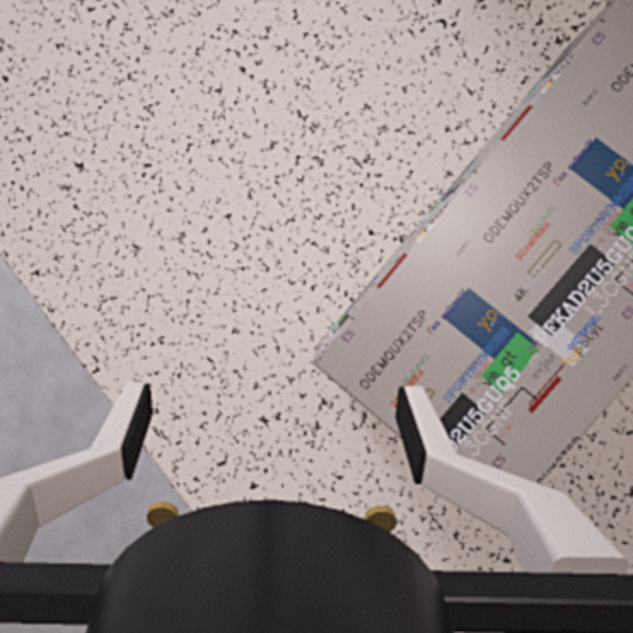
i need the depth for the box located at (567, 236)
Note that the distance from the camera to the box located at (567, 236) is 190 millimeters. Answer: 190 millimeters
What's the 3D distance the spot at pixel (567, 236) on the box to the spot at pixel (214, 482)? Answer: 183 millimeters
